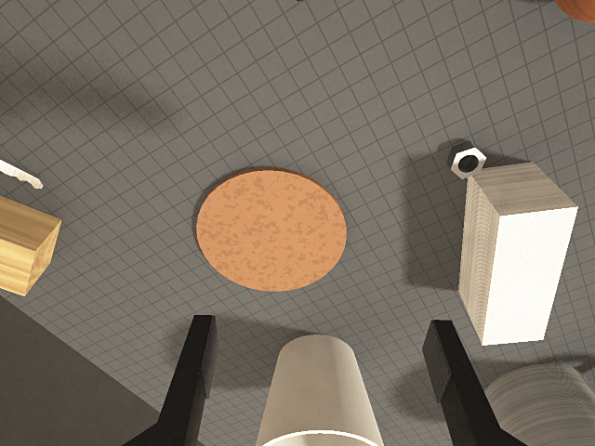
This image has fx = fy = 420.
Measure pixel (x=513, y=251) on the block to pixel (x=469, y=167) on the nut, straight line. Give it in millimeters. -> The direct distance between pixel (x=513, y=251) on the block and pixel (x=469, y=167) on the nut works out to 50 mm.
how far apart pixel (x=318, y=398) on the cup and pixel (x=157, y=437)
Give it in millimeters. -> A string stretched from pixel (x=318, y=398) on the cup to pixel (x=157, y=437) would measure 179 mm.
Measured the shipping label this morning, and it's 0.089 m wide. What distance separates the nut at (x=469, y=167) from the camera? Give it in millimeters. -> In camera coordinates, the nut at (x=469, y=167) has a depth of 223 mm.
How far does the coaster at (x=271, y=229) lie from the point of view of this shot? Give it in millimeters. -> The z-distance from the camera to the coaster at (x=271, y=229) is 248 mm.
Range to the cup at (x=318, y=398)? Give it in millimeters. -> The scene depth at the cup at (x=318, y=398) is 255 mm.
